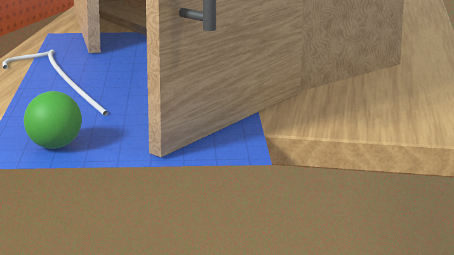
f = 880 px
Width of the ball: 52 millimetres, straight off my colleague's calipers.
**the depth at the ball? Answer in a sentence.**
The distance between the lens and the ball is 799 millimetres.

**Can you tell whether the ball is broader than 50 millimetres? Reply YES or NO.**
YES

